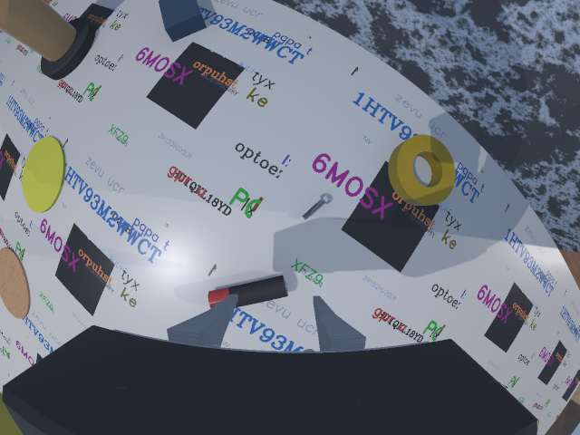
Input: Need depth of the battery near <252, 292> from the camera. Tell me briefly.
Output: Maybe 201 mm.
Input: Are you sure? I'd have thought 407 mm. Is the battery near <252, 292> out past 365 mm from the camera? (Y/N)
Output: N
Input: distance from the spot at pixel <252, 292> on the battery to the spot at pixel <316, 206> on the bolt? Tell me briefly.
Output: 87 mm
